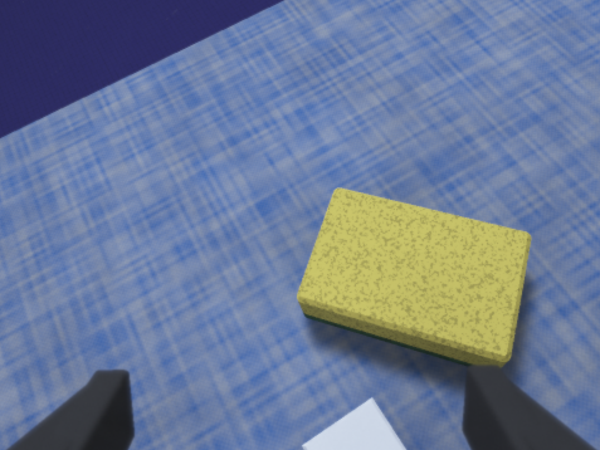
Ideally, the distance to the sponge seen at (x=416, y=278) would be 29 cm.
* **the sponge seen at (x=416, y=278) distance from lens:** 22.3 cm
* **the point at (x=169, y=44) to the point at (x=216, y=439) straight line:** 151.3 cm
